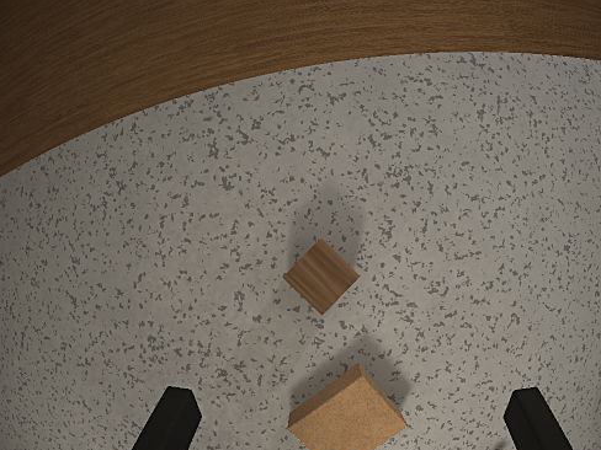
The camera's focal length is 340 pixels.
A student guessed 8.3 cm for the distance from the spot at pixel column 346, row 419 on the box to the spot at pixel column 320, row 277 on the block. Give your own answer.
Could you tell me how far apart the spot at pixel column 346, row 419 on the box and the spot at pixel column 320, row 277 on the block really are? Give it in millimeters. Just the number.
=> 114
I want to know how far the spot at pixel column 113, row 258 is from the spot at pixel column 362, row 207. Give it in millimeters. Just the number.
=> 221
